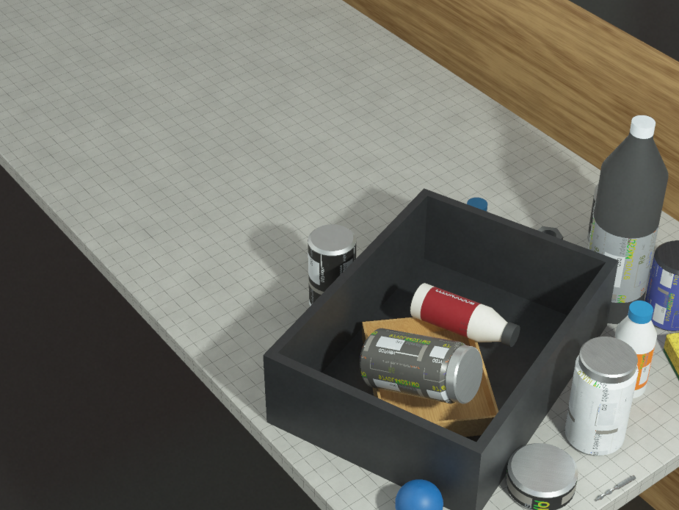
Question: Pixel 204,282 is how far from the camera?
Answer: 1.84 m

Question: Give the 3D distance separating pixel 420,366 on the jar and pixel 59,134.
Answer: 0.88 m

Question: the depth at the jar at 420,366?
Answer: 1.54 m

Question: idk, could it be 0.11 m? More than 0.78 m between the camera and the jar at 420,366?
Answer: Yep

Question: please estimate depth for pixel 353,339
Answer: 1.75 m

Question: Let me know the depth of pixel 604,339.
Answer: 1.54 m

